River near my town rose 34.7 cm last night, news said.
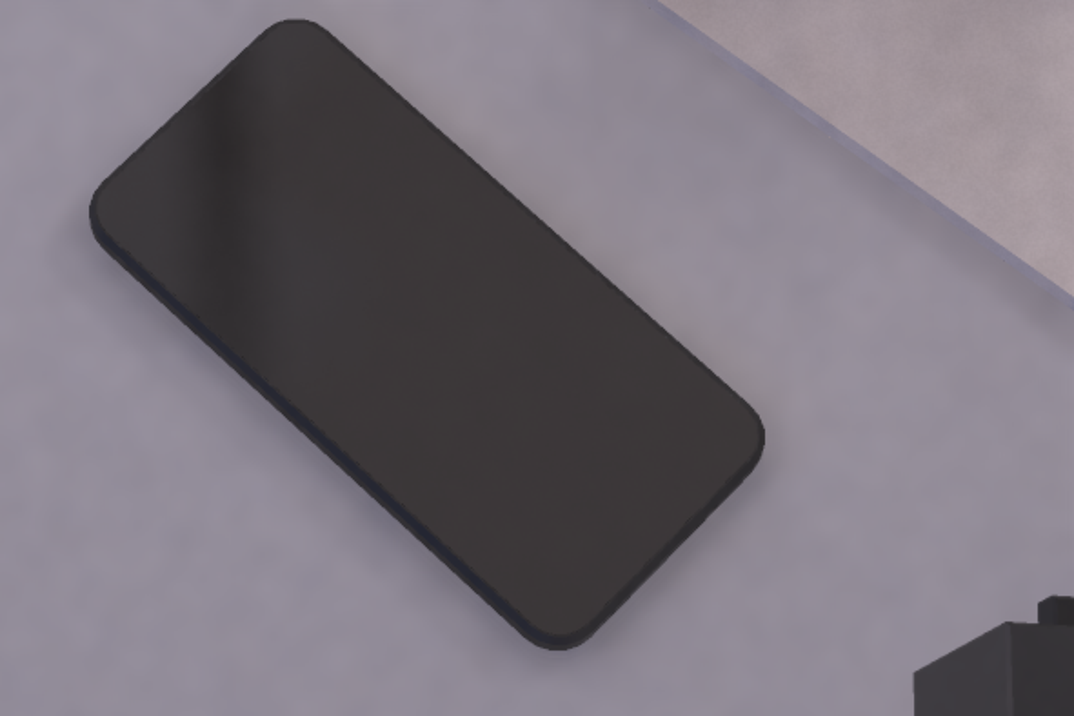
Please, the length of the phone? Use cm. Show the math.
Depth: about 80.4 cm
Opposite edges: (185, 105), (672, 553)
Apparent span = sqrt((672 - 185)^2 + (553 - 105)^2) = 662 px
Focal length: about 3510 px
Physical span = depth * apparent span / focal length = 80.4 * 662 / 3510 = 15.2 cm
